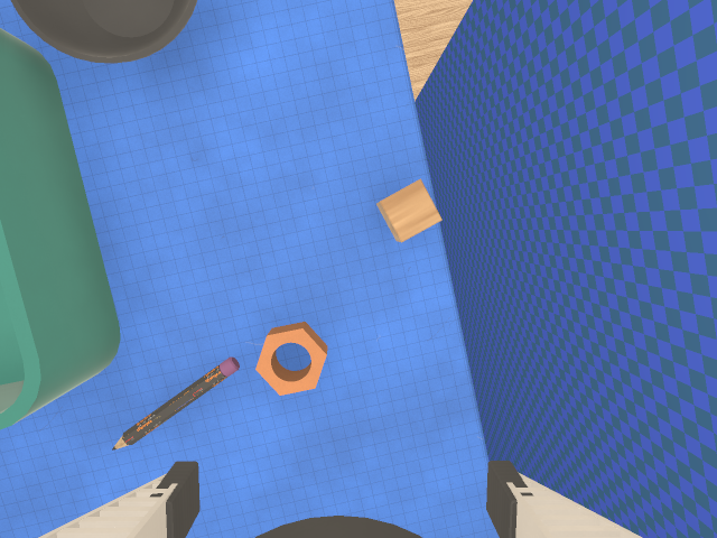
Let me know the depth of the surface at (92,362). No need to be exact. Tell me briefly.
Its depth is about 0.25 m.
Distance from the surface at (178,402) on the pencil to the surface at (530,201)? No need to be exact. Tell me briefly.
Roughly 0.42 m in a straight line.
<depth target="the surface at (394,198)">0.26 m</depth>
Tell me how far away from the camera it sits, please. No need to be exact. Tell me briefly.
It's 0.26 m away.
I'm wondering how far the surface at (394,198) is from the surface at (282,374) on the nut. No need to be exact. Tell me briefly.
0.13 m
